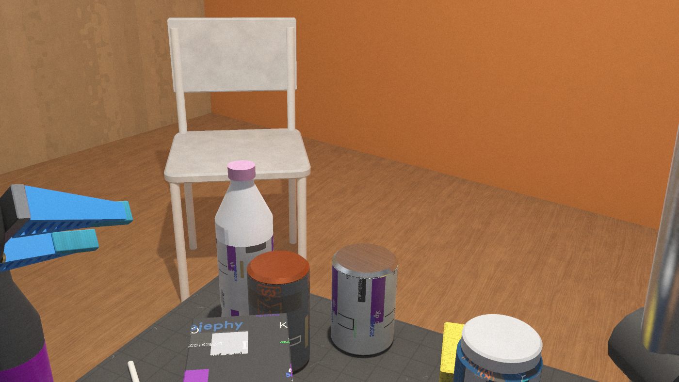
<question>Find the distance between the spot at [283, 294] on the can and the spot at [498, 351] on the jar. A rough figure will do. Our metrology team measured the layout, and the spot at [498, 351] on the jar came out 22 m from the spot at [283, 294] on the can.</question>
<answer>Roughly 22 cm. The 22 m figure must have the wrong number or unit.</answer>
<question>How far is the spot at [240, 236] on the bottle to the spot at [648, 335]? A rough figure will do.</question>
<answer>Somewhere around 40 cm.</answer>
